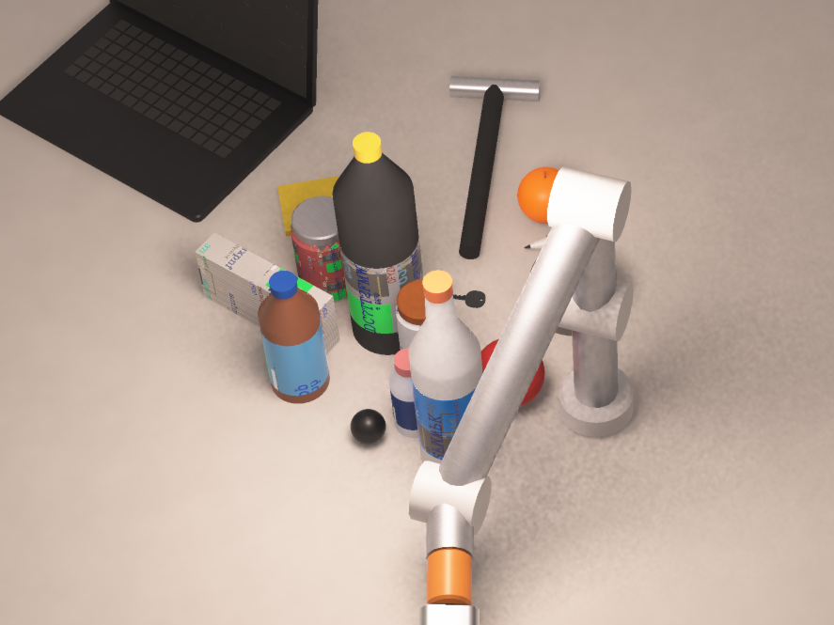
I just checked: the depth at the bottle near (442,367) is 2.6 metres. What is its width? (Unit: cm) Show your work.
Distance from the camera = 260.0 cm (given)
Endpoints: (411, 370), (481, 362)
Size in the image = √((481 − 411)² + (370 − 362)²) = 70 px
Focal length ≈ 2520 px
Actual size = distance from the camera × size in the image / focal length = 260.0 × 70 / 2520 = 7.2 cm
